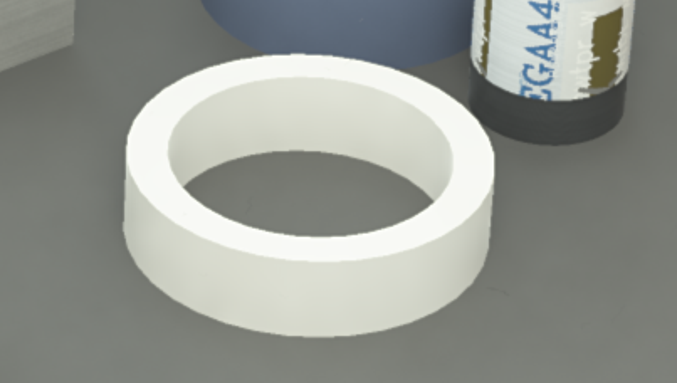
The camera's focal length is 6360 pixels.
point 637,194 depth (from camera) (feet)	5.6
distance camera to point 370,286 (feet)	5.4
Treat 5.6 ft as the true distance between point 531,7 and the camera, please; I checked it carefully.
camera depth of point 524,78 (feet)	5.6
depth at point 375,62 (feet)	5.8
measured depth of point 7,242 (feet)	5.5
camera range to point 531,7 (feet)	5.6
